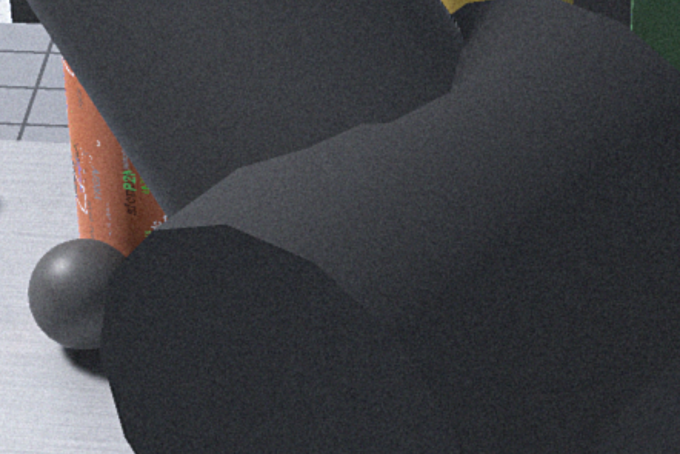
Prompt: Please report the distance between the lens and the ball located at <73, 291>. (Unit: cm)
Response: 113.9 cm

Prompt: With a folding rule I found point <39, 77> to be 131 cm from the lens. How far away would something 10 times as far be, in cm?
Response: 1310 cm

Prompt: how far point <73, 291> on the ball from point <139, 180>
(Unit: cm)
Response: 4.7 cm

